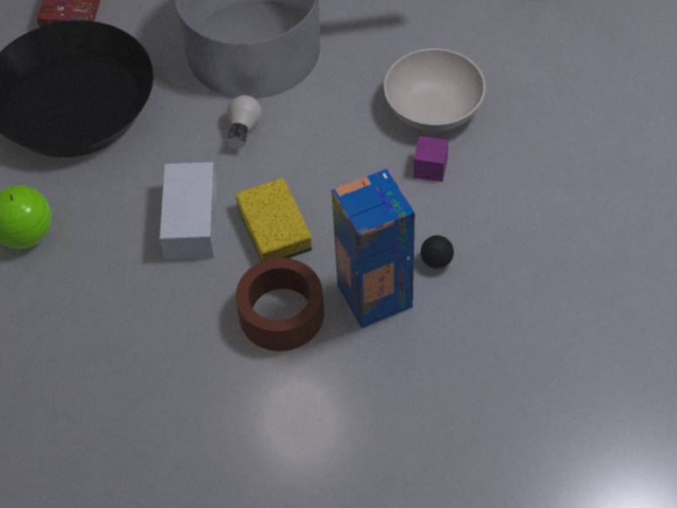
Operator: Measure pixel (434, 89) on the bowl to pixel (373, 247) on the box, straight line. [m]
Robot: about 0.42 metres
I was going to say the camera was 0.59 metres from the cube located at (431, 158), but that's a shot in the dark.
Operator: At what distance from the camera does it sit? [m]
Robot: about 1.79 metres
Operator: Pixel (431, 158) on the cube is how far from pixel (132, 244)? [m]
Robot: about 0.41 metres
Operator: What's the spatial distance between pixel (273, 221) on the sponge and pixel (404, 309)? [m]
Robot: about 0.21 metres
